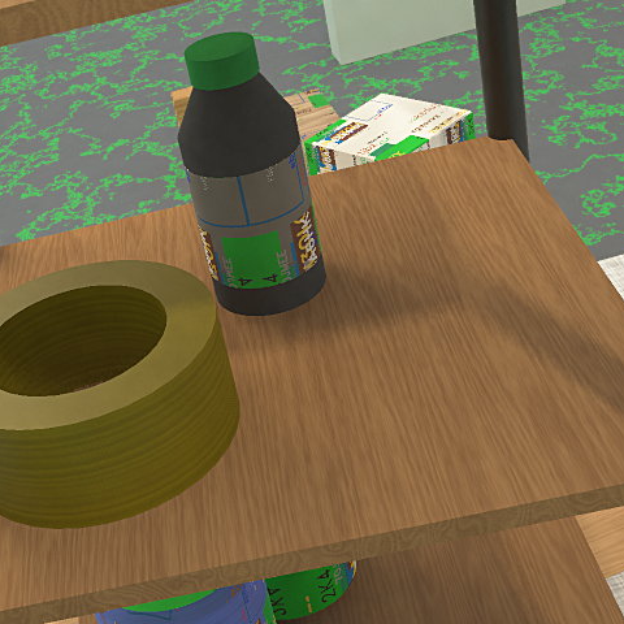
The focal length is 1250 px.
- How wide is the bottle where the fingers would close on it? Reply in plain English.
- I'd say 5 centimetres.
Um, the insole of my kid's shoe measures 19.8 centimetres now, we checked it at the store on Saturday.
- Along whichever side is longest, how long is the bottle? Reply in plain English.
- It's 12.6 centimetres long.
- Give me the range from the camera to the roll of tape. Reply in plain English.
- 44.7 centimetres from the camera.
